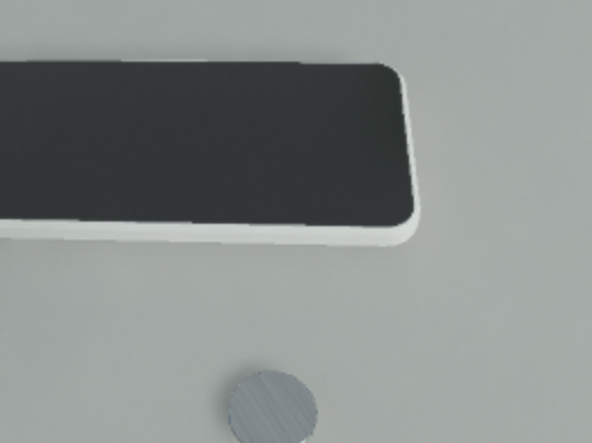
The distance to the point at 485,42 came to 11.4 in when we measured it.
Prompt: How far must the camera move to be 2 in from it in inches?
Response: 9.4 in

